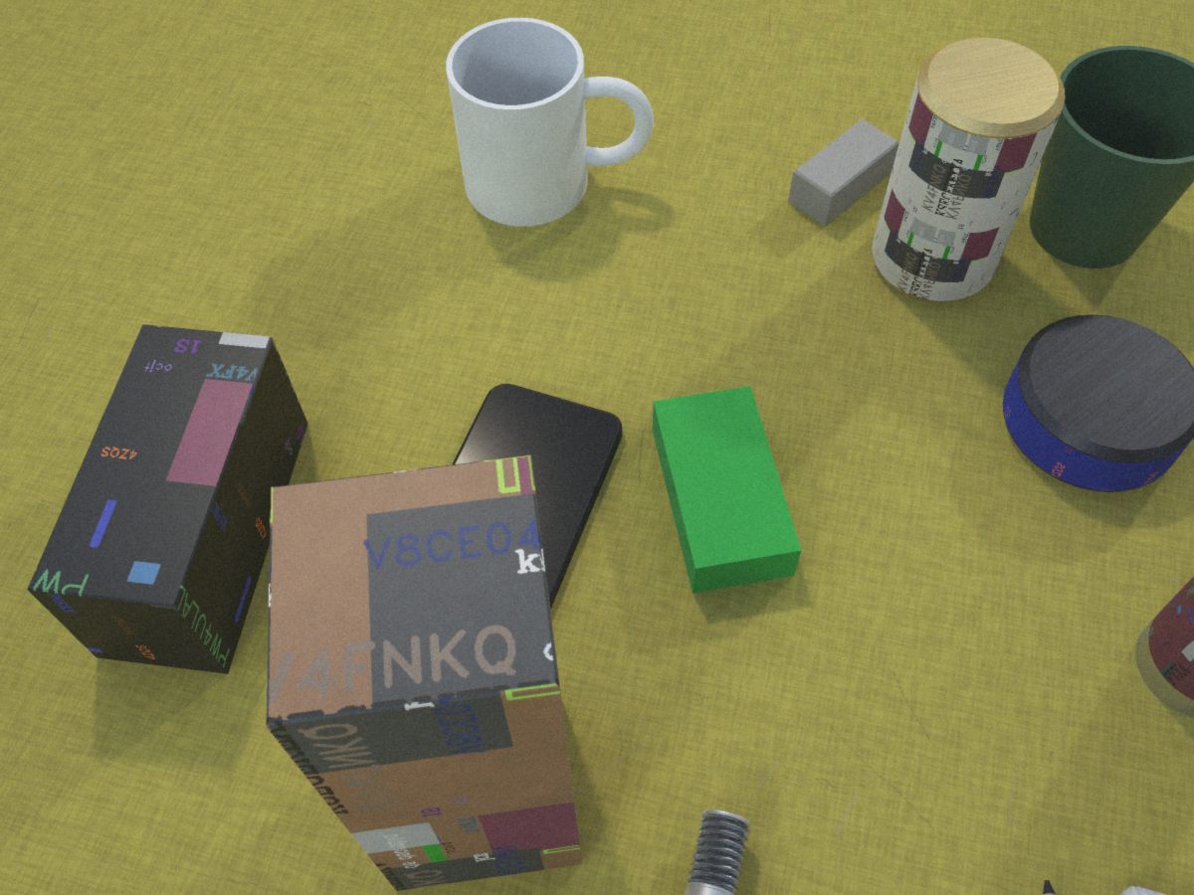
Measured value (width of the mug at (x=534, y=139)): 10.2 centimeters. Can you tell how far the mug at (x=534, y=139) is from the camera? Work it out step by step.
Real size = 10.2 cm, as given
Edges: (456, 132), (648, 101)
Size in pixels = √((648 - 456)² + (132 - 101)²) = 194 px
Focal length ≈ 1150 px
Depth = focal length · real size / size in pixels = 1150 · 10.2 / 194 = 60.5 cm
